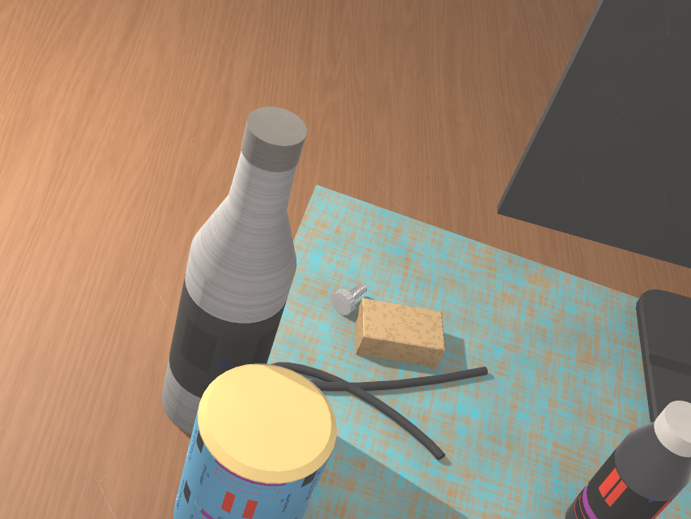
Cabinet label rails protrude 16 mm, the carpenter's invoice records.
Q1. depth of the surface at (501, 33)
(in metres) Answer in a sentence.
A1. The depth is 1.062 m.

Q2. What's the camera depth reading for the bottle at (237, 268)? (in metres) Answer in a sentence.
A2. The camera is 0.505 m from the bottle at (237, 268).

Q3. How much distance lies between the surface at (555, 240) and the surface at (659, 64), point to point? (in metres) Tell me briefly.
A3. Close to 0.285 m.

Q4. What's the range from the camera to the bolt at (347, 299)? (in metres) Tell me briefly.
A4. 0.697 m, roughly.

